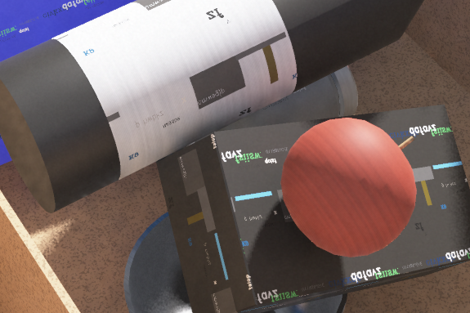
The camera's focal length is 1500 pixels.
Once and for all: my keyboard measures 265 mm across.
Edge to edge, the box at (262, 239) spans 98 mm.
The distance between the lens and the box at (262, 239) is 799 mm.
